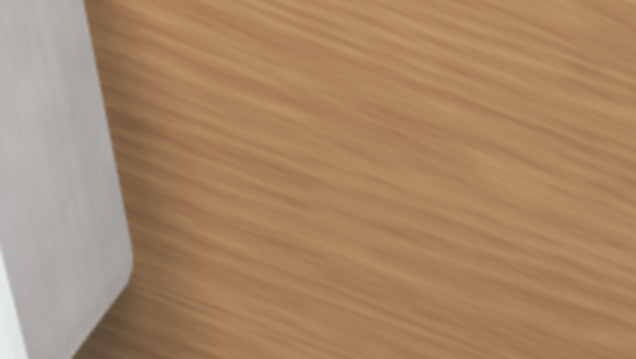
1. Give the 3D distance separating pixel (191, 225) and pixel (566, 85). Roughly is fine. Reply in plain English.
The distance is about 14 centimetres.
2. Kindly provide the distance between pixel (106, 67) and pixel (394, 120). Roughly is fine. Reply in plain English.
My estimate is 10 centimetres.
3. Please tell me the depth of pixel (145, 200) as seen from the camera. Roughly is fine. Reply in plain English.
Roughly 39 centimetres.
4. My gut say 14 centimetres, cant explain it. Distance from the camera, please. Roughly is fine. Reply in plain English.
The camera is 39 centimetres from pixel (145, 200).
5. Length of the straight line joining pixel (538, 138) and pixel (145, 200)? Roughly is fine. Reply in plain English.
Somewhere around 14 centimetres.
